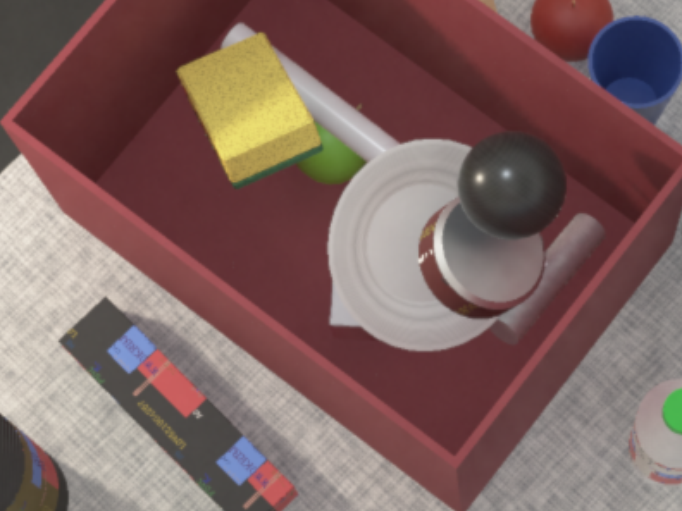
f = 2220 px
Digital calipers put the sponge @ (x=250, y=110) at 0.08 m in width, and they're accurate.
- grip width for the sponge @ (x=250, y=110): 0.08 m
